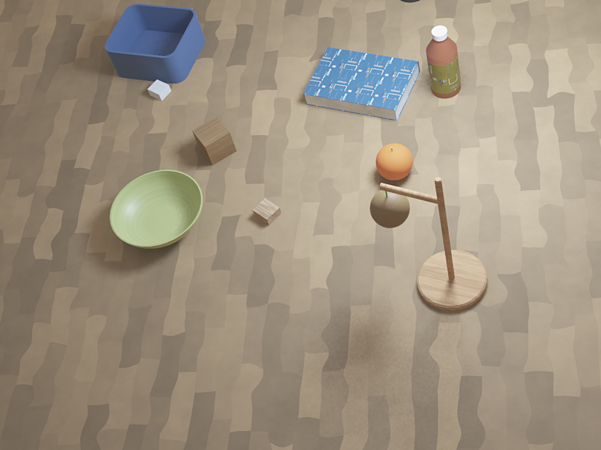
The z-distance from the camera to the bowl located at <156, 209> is 2.1 meters.
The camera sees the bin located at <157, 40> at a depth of 2.5 meters.
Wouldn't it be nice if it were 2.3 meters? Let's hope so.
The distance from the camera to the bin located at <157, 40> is 2.5 meters.
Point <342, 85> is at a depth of 2.2 meters.
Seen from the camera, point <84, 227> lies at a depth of 2.2 meters.
